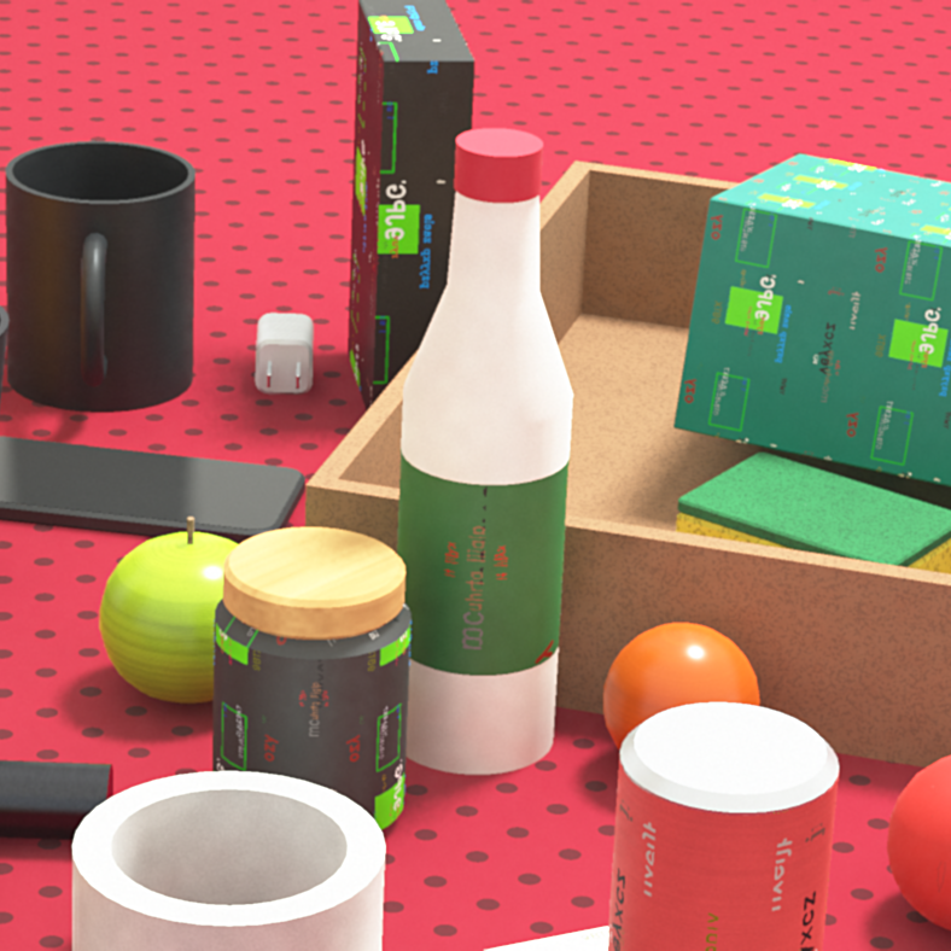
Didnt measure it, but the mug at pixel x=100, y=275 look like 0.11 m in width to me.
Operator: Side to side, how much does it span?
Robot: 0.08 m
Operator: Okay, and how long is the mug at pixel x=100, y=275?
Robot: 0.13 m
